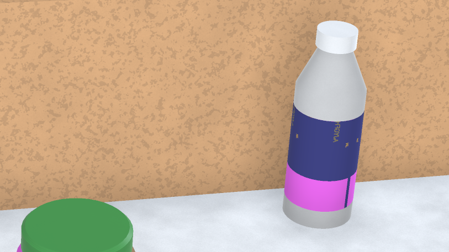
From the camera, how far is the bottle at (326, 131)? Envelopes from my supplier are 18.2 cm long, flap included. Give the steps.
Actual size ≈ 16.0 cm
Edge pixels: (315, 228), (338, 21)
Size in pixels = sqrt((338 - 315)^2 + (228 - 21)^2) = 208 px
Focal length ≈ 1450 px
Depth = focal length * actual size / size in pixels = 1450 * 16.0 / 208 = 111.5 cm
